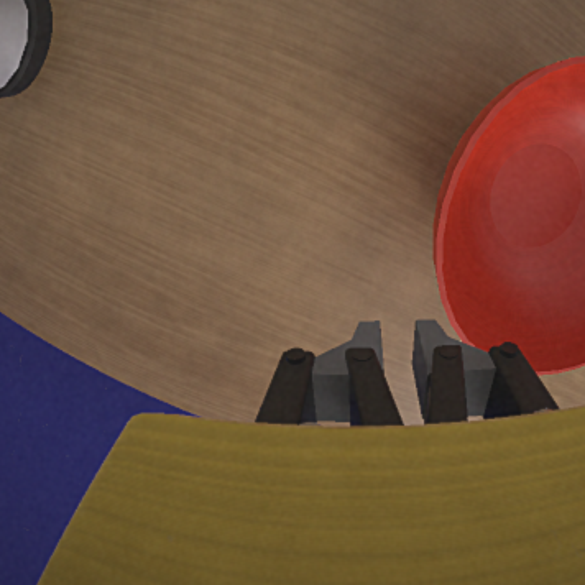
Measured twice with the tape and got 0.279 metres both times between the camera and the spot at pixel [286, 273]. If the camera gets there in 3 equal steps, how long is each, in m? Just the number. 0.093
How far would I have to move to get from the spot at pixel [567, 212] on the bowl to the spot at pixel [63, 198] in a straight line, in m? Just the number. 0.404
